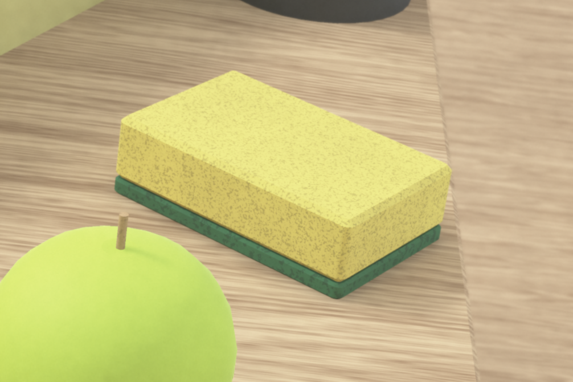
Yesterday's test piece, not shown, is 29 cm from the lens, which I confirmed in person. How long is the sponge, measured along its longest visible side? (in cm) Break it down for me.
Depth ≈ 69.8 cm
Opposite edges: (127, 115), (426, 247)
Size in the image = √((426 − 127)² + (247 − 115)²) = 327 px
Focal length ≈ 2060 px
Physical size = depth × size in the image ÷ focal length = 69.8 × 327 ÷ 2060 = 11.1 cm
